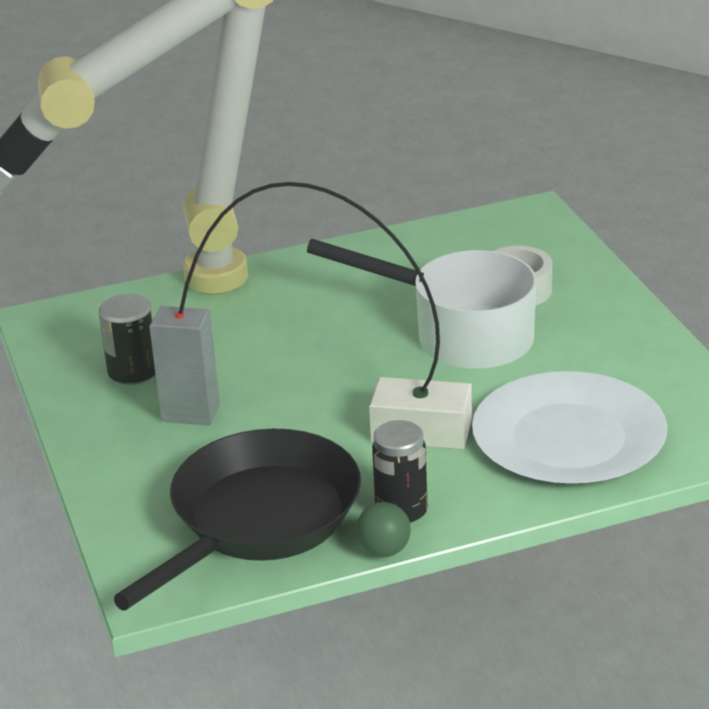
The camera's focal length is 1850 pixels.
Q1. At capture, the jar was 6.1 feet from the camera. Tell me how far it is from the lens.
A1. 6.1 feet

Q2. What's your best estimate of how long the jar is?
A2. 0.3 feet

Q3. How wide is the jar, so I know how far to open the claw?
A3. 0.2 feet

